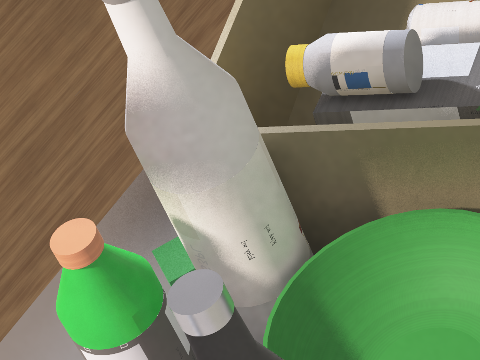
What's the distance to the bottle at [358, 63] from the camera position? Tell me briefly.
The depth is 1068mm.

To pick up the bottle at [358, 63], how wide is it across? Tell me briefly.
Maybe 43mm.

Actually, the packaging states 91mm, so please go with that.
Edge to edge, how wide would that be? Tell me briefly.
91mm wide.

